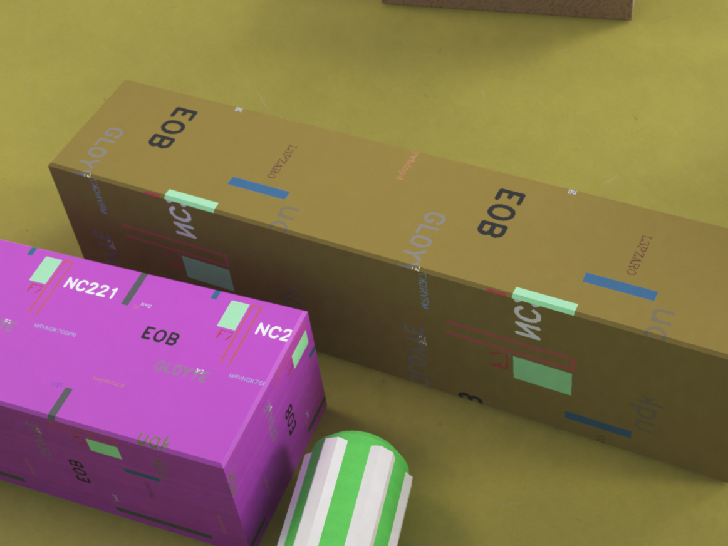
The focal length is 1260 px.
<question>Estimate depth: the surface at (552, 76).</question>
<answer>16.4 inches.</answer>
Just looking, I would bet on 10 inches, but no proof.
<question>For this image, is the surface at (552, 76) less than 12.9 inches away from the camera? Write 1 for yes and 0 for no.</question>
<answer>0</answer>
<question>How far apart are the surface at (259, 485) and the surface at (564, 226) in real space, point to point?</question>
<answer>3.8 inches.</answer>
